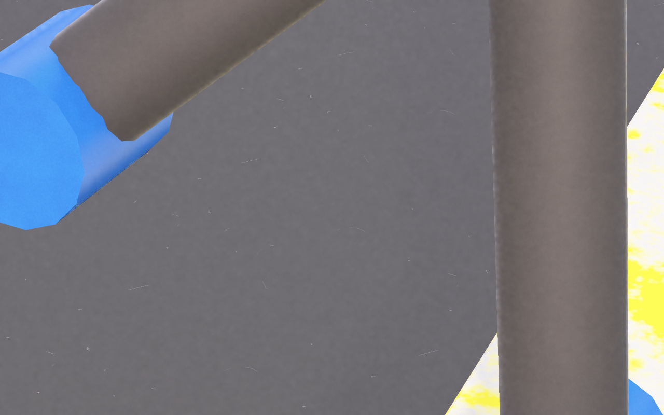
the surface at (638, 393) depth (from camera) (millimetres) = 1243
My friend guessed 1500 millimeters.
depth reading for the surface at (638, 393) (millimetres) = 1243
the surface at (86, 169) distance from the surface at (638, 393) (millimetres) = 270
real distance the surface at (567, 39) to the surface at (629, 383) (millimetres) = 198
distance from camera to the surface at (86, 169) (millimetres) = 1170
